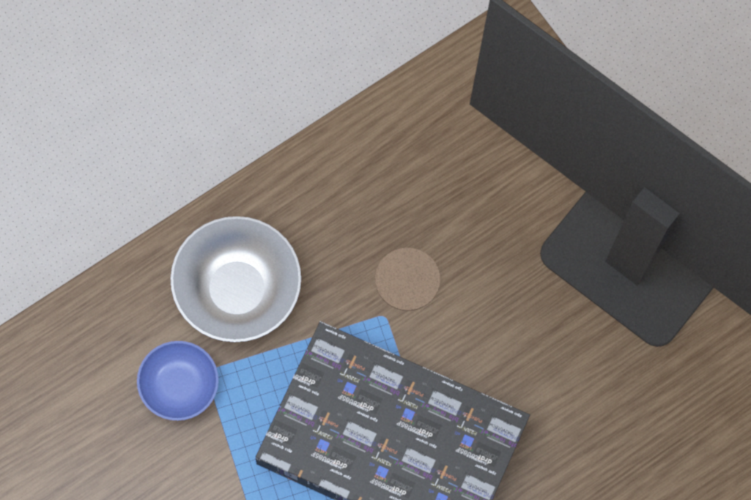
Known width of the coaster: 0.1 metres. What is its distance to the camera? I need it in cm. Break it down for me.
Physical size: about 10.0 cm, as given
Endpoints: (385, 256), (429, 301)
Size in the image = sqrt((429 - 385)^2 + (301 - 256)^2) = 63 px
Focal length: about 2190 px
Depth = focal length * physical size / size in the image = 2190 * 10.0 / 63 = 347.6 cm
